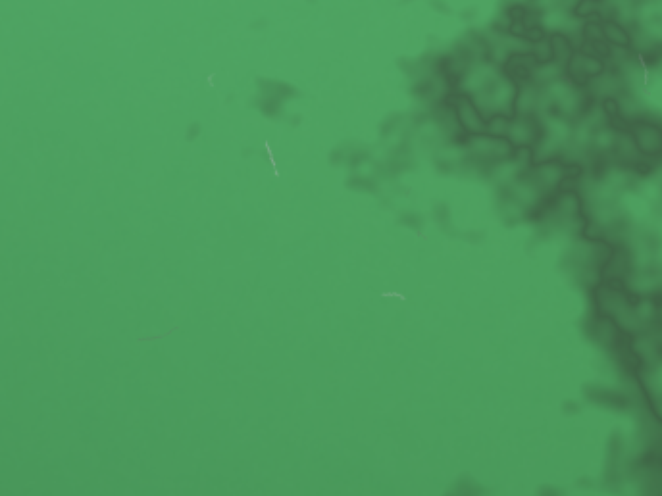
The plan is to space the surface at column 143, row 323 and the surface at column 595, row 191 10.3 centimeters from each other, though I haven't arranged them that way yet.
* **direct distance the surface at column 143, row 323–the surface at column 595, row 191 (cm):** 13.7
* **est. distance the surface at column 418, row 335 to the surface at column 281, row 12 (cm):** 11
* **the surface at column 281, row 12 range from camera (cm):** 27.1
